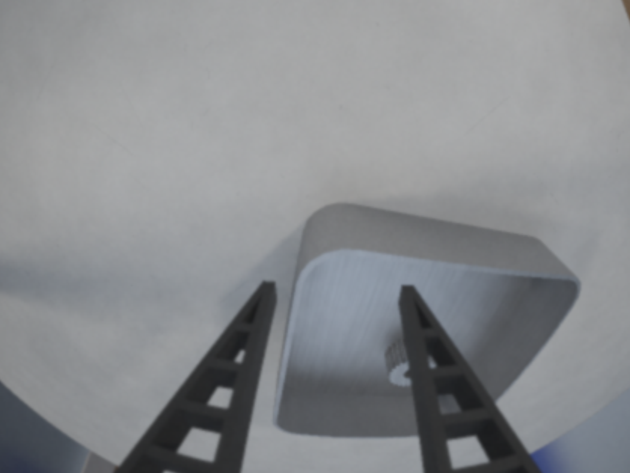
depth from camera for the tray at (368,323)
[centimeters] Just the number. 22.7
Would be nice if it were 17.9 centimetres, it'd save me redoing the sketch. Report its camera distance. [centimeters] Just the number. 22.7
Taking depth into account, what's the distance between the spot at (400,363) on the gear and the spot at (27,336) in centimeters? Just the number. 45.7
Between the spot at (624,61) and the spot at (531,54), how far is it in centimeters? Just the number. 9.6
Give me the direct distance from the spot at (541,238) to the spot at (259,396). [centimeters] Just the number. 28.9
